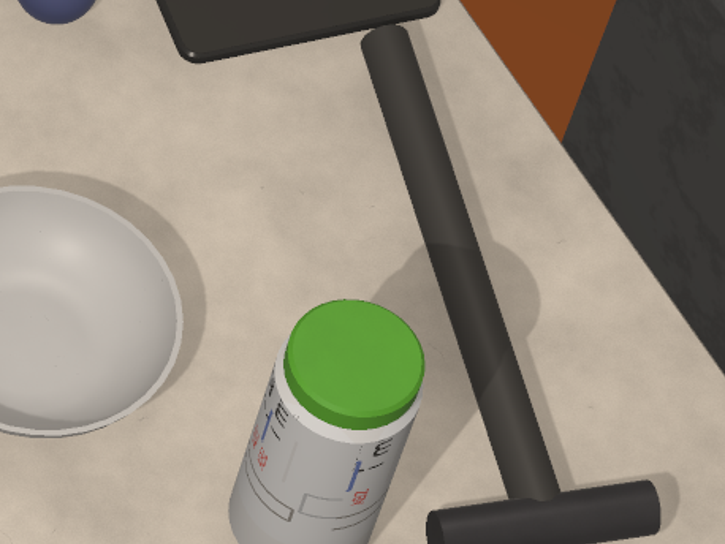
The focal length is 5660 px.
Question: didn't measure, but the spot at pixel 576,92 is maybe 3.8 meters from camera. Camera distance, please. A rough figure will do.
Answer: approximately 3.6 meters

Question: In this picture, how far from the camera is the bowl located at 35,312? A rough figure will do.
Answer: approximately 2.7 meters

